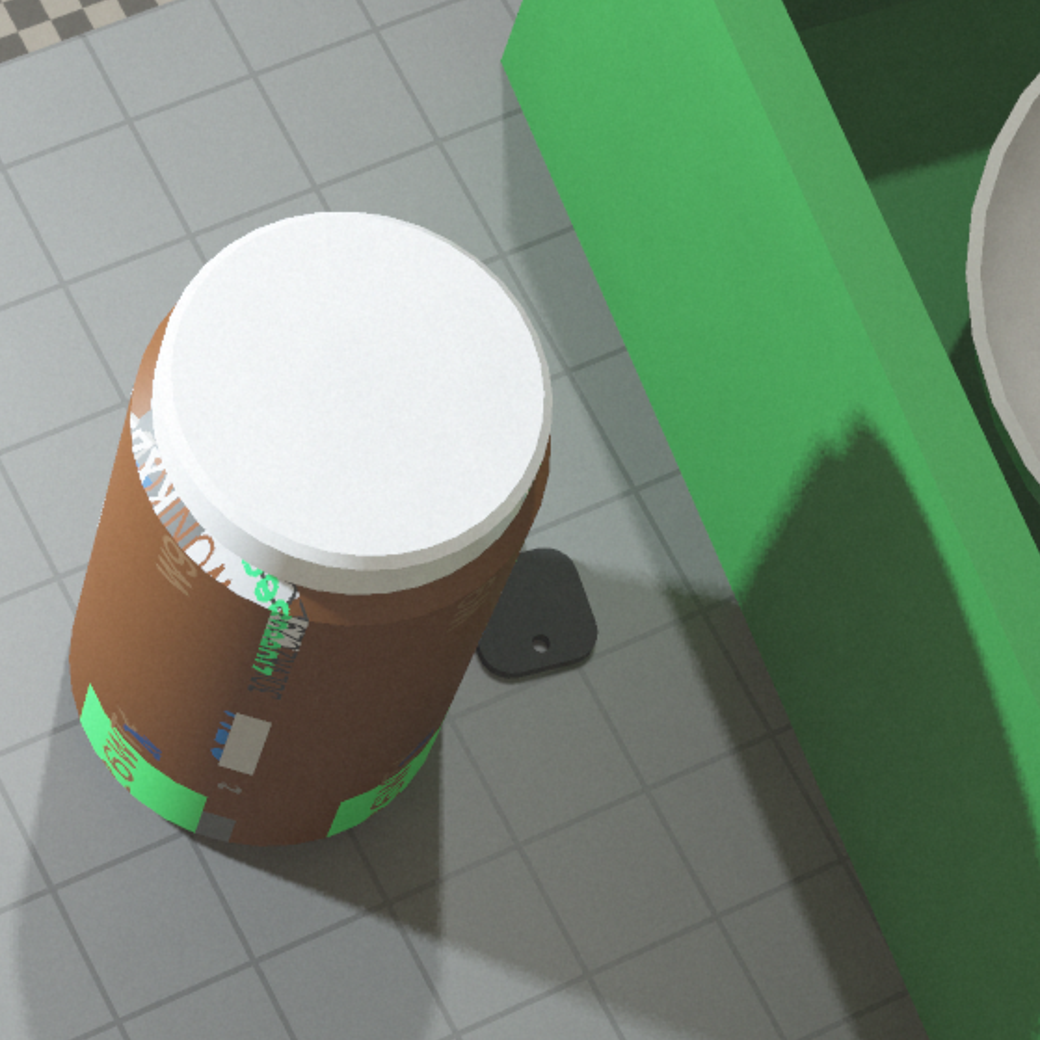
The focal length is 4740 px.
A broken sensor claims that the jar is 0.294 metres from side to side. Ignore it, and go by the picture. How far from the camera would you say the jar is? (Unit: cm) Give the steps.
True span ≈ 7.6 cm
Endpoints: (112, 473), (502, 585)
Span in the image = √((502 - 112)² + (585 - 473)²) = 406 px
Distance = focal length · true span / span in the image = 4740 · 7.6 / 406 = 88.7 cm
